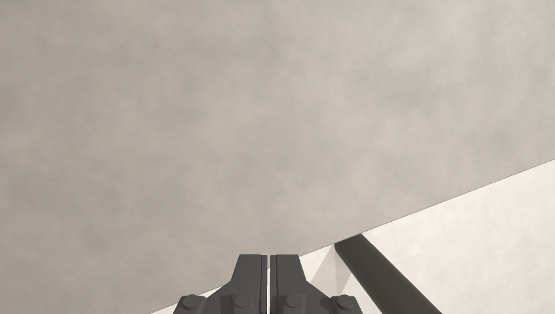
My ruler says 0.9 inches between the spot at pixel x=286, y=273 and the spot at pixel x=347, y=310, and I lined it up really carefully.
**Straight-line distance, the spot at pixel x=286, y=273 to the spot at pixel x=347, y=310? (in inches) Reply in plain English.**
I get 0.9 inches.

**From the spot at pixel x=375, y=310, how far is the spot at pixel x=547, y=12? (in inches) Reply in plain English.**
I get 37.5 inches.

